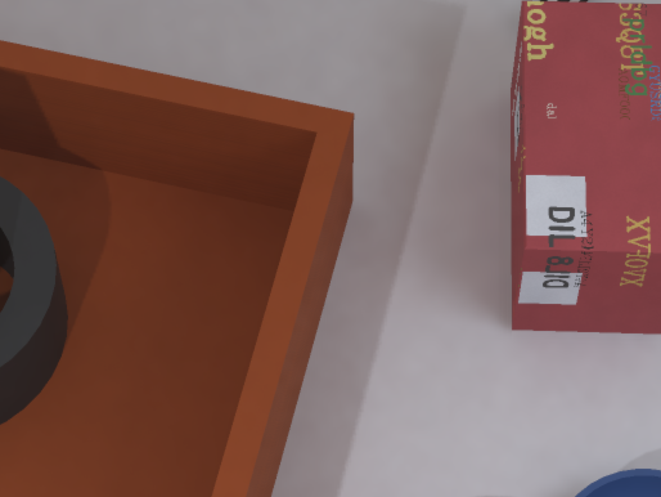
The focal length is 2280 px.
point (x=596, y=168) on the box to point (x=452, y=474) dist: 14 centimeters
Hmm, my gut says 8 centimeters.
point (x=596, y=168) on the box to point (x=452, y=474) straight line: 14 centimeters
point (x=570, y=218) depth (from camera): 93 centimeters
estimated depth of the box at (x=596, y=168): 94 centimeters
